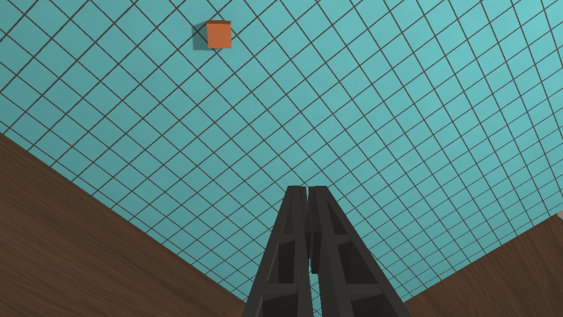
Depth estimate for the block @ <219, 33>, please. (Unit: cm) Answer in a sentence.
The block @ <219, 33> sits about 34.3 centimetres away.
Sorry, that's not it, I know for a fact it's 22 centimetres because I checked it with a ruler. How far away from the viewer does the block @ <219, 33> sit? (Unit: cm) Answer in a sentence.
You said it's 22 centimetres.
